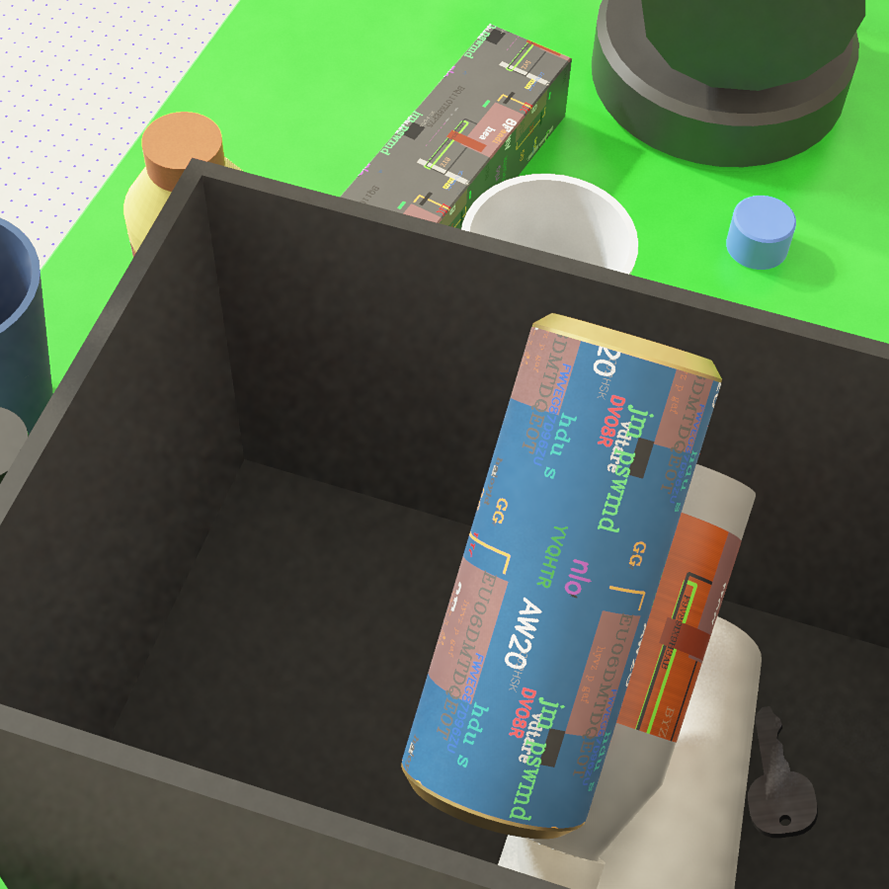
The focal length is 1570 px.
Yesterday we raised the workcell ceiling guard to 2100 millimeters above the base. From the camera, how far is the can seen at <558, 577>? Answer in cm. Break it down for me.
True size ≈ 5.1 cm
Endpoints: (464, 553), (650, 609)
Apparent size = √((650 - 464)² + (609 - 553)²) = 194 px
Distance = focal length · true size / apparent size = 1570 · 5.1 / 194 = 41.3 cm
